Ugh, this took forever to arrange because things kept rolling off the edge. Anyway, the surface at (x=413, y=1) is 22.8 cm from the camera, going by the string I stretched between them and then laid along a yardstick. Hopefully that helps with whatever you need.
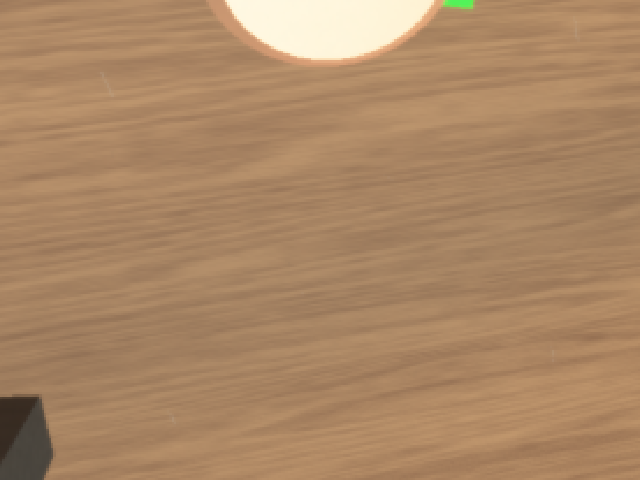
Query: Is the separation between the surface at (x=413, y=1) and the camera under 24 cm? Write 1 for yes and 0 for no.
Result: 1
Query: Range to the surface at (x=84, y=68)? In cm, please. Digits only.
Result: 38
